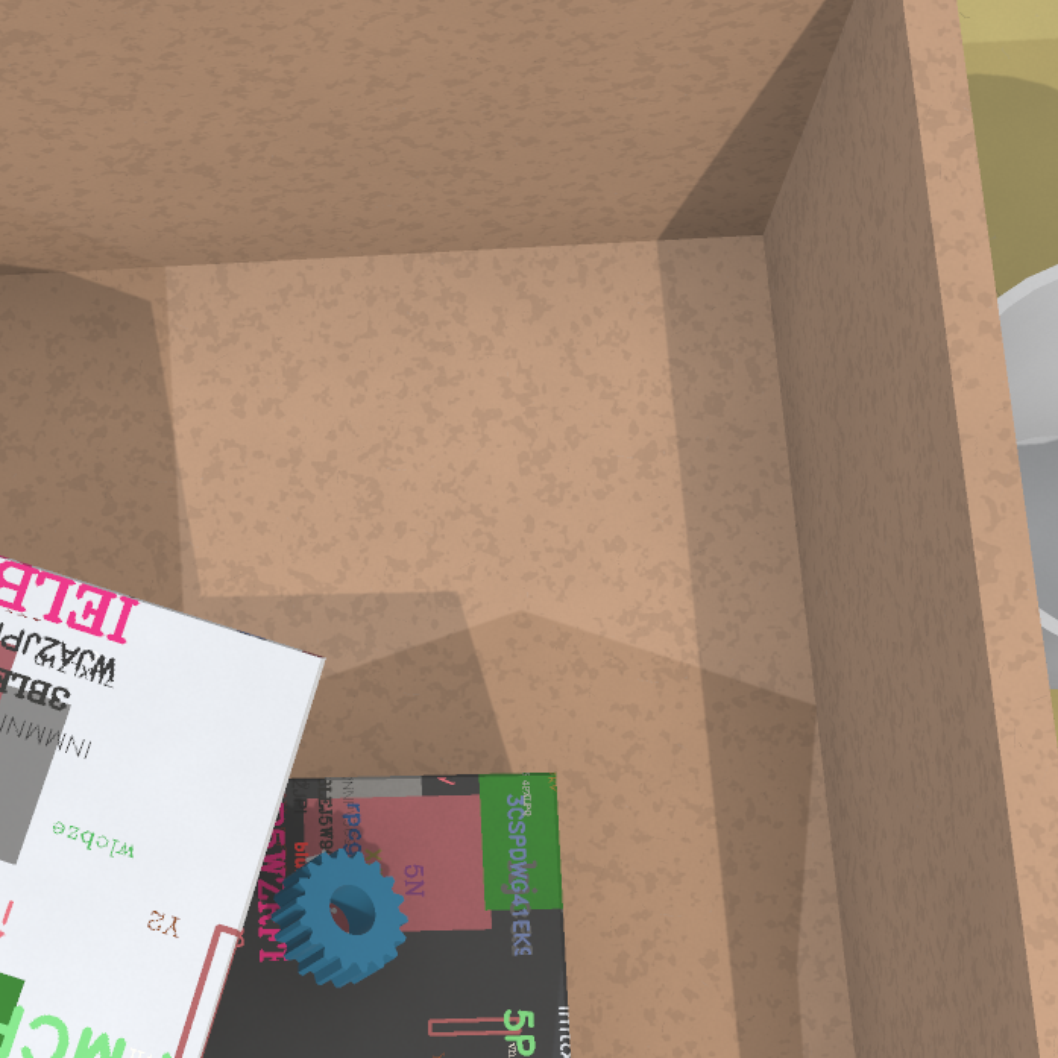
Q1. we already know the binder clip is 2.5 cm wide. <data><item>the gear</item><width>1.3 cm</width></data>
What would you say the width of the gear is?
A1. 1.3 cm.

